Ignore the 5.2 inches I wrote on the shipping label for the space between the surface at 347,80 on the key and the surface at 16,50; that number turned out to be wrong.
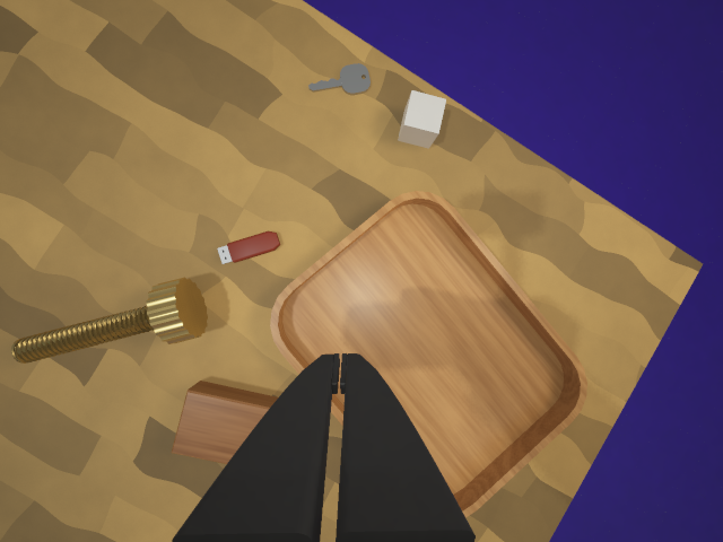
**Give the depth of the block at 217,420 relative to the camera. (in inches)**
about 9.6 inches

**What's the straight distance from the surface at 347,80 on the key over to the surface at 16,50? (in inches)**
about 11 inches

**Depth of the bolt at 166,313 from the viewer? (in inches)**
about 8.8 inches

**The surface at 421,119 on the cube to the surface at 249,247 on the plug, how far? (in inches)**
about 7 inches

